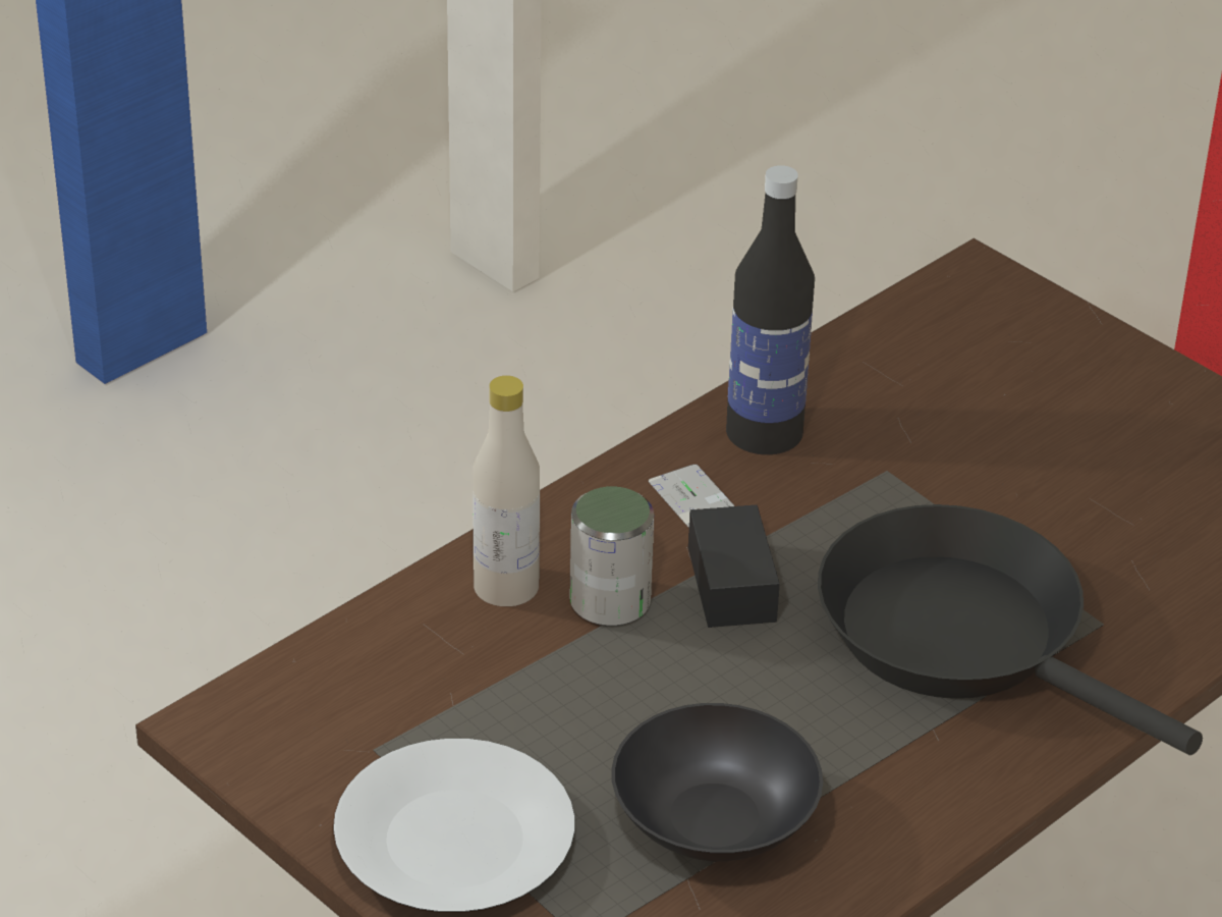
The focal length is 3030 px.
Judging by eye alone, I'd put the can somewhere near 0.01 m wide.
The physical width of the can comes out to 0.07 m.
